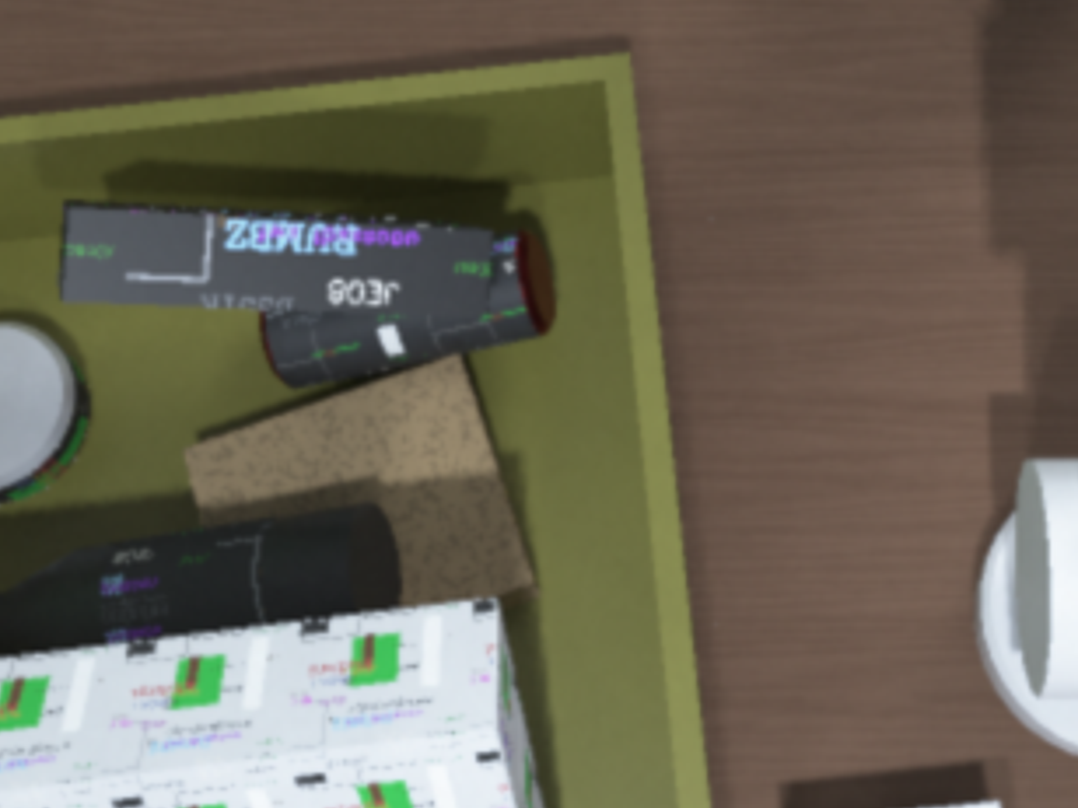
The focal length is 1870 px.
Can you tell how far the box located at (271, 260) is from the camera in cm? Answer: 75.6 centimeters
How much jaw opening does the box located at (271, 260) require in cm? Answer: 4 centimeters
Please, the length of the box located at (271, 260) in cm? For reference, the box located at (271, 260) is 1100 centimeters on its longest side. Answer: About 16.8 centimeters, going by the photo. Is 1100 centimeters a typo?
